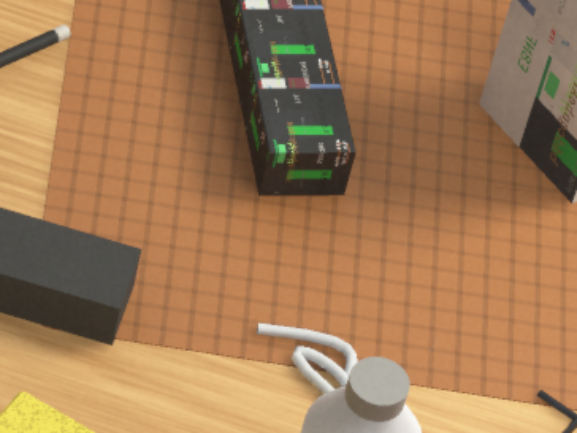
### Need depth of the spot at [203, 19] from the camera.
1.95 m

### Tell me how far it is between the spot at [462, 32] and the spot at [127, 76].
0.21 m

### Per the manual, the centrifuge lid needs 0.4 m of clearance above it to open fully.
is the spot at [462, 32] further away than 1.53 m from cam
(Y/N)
Y

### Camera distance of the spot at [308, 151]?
1.84 m

